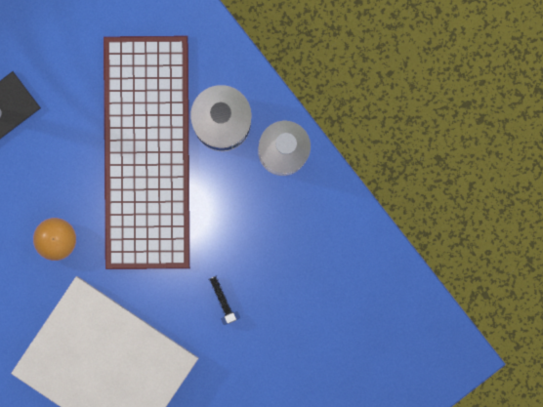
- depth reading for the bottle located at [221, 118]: 3.7 metres.
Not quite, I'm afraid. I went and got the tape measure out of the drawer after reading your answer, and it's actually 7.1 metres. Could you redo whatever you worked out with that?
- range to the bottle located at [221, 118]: 7.1 metres.
